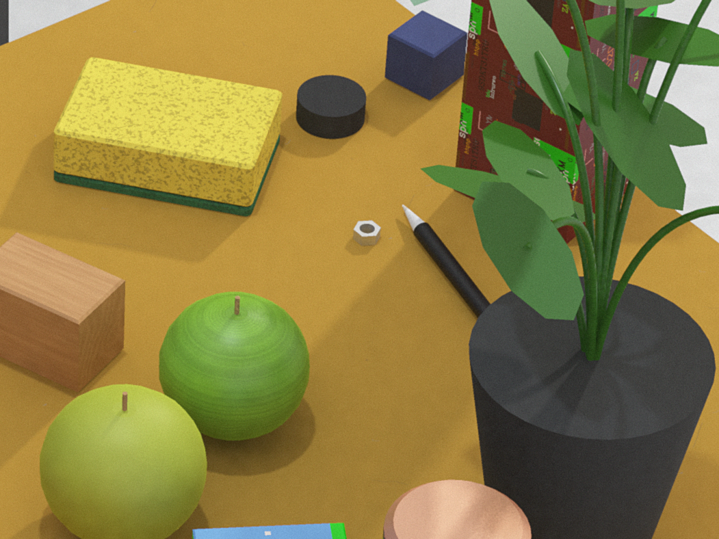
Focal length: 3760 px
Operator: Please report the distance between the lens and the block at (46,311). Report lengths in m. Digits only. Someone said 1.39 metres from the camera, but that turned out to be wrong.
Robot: 1.89
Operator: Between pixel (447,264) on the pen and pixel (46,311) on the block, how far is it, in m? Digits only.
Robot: 0.23
